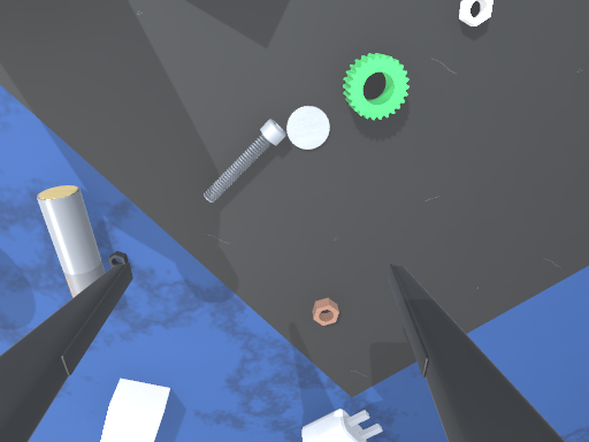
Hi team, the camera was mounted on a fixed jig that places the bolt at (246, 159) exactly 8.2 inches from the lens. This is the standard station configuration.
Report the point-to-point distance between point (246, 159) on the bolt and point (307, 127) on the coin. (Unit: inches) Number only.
1.5
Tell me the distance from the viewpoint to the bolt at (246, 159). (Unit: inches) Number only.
8.2
